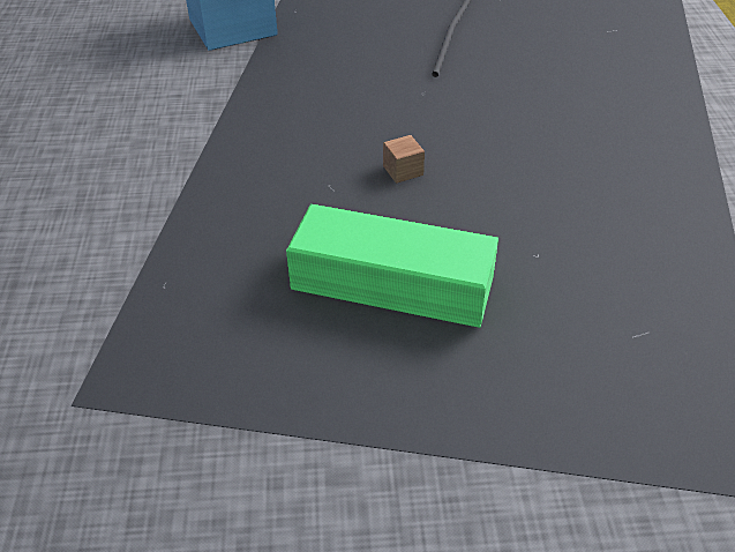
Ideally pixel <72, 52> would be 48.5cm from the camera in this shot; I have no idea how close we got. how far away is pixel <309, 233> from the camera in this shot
approx. 45.7cm
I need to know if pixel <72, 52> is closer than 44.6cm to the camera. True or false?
false
